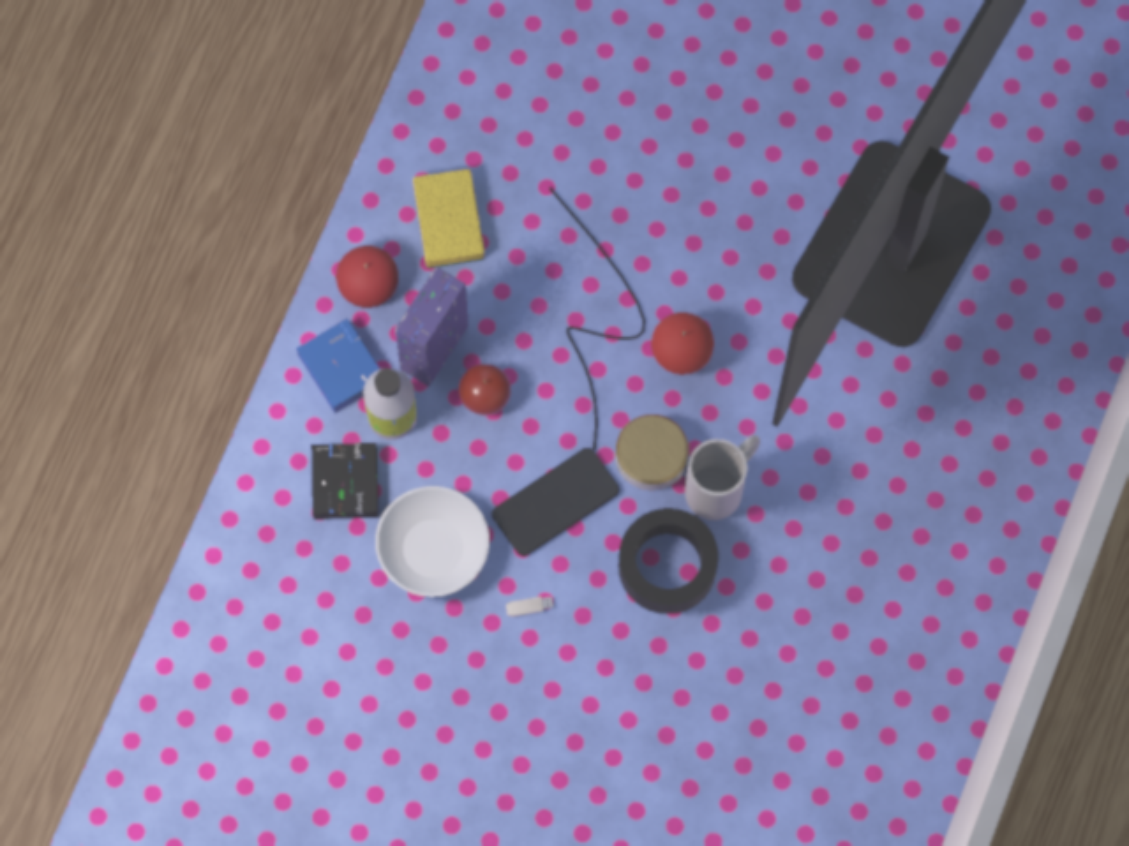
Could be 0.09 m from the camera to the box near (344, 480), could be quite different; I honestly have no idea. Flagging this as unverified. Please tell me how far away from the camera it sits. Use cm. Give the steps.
Actual span ≈ 7.3 cm
Endpoints: (313, 482), (376, 480)
Apparent span = sqrt((376 - 313)^2 + (482 - 480)^2) = 63 px
Focal length ≈ 3700 px
Depth = focal length * actual span / apparent span = 3700 * 7.3 / 63 = 428.7 cm
